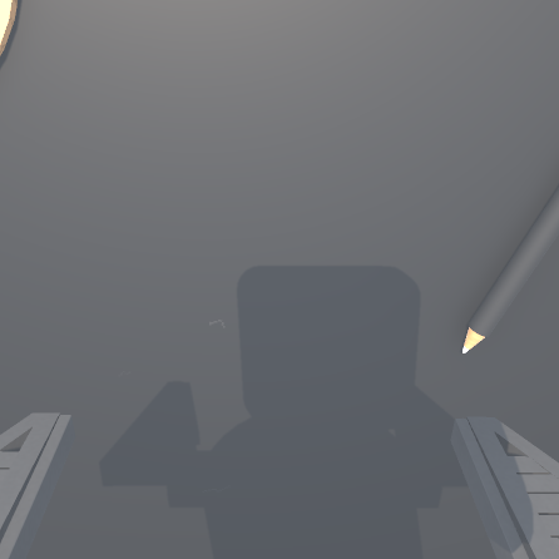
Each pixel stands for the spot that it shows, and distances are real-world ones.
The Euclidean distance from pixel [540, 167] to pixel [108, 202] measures 0.122 m.
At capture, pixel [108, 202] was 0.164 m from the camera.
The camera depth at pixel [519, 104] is 0.158 m.
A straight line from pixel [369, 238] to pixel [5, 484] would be 0.121 m long.
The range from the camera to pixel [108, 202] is 0.164 m.
